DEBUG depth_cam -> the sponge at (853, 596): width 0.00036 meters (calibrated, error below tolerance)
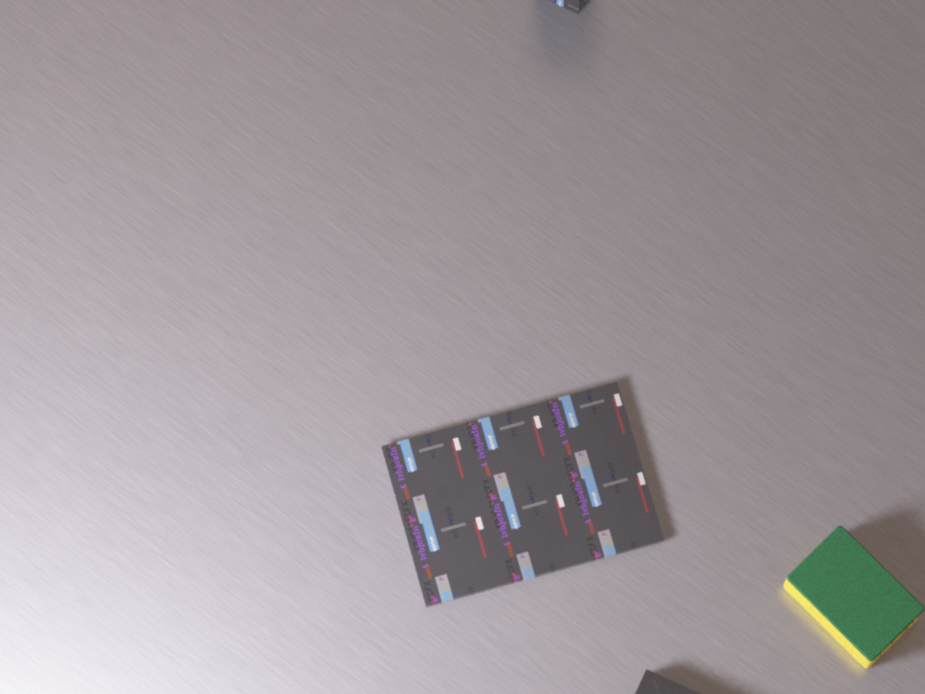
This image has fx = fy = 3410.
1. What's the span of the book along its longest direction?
0.2 meters end to end.
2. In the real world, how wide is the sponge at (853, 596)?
It looks closer to 0.07 meters, so I'd double-check that 0.00036 meters.
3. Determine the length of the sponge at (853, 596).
I make the sponge at (853, 596) about 0.1 meters.
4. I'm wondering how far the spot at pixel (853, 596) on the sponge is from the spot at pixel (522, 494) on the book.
0.28 meters or so.
